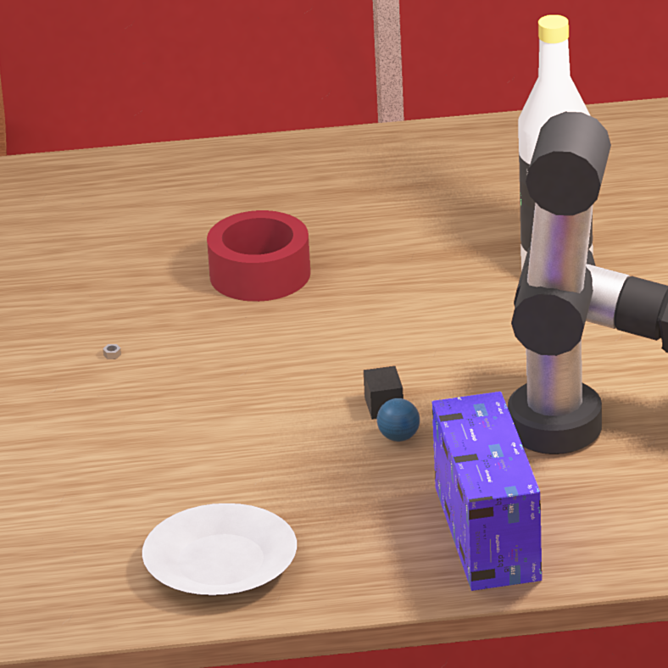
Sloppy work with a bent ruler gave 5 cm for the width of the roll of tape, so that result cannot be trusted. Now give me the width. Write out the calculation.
Distance from the camera ≈ 378.7 cm
Edge pixels: (209, 259), (308, 252)
Size in the image = √((308 − 209)² + (259 − 252)²) = 99 px
Focal length ≈ 3590 px
True size = distance from the camera × size in the image ÷ focal length = 378.7 × 99 ÷ 3590 = 10.4 cm
